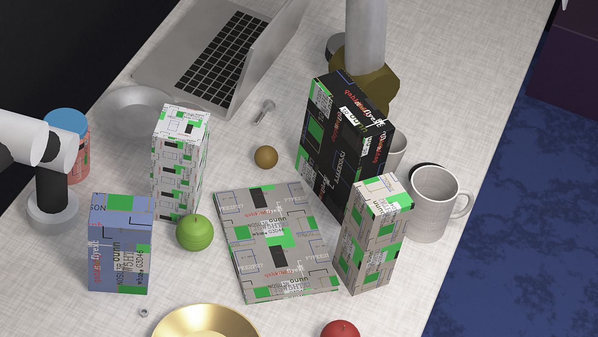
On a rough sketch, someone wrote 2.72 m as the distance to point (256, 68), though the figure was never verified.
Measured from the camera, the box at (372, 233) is 1.63 m away.
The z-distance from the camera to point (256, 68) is 1.95 m.
